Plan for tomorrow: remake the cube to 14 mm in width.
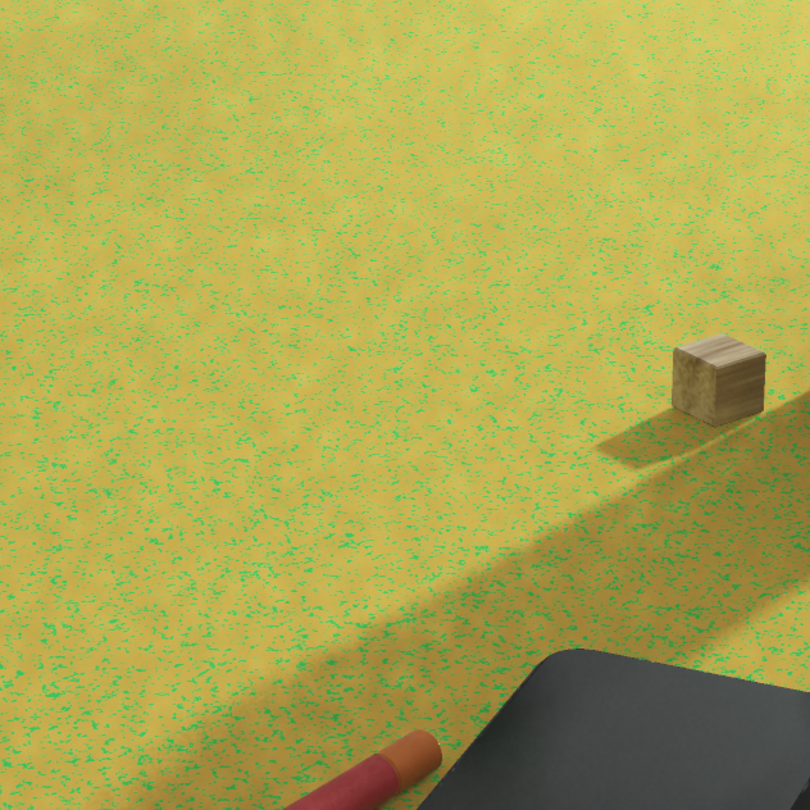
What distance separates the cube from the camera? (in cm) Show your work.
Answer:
Physical size ~ 2.3 cm
Endpoints: (673, 378), (764, 382)
Size in pixels = sqrt((764 - 673)**2 + (382 - 378)**2) = 91 px
Focal length ~ 3020 px
Distance = focal length * physical size / size in pixels = 3020 * 2.3 / 91 = 76.3 cm
